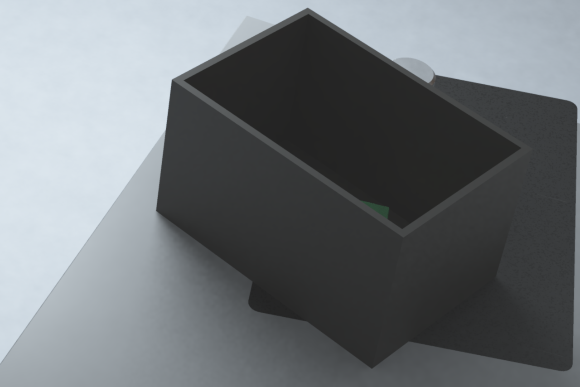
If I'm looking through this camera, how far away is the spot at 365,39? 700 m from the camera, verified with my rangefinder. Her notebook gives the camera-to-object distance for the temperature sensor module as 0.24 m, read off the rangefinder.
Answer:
I think there's been a mix-up: it looks like 3.87 m, not 700 m.
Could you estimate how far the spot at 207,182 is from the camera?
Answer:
2.31 m
